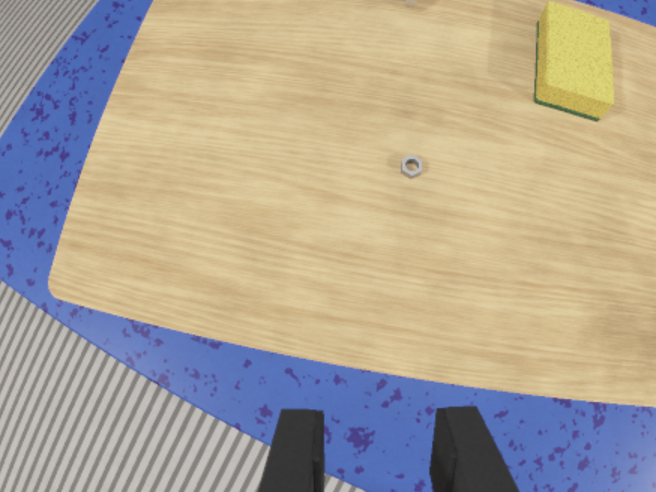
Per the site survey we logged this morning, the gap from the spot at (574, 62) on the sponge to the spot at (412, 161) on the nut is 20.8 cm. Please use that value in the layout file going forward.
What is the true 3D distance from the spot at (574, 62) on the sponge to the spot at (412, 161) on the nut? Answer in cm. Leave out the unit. 20.8
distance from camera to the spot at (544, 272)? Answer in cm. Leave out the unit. 44.1
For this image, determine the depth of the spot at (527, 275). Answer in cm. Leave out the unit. 44.1
